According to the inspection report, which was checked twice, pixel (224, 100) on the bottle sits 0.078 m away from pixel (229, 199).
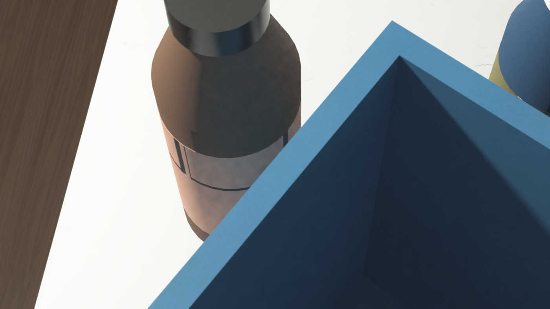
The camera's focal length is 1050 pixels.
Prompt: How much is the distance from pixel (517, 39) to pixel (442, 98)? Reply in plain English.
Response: Straight line: 0.113 m.

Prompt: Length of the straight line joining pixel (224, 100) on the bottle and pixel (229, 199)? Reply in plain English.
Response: No need to estimate: it's 0.078 m.

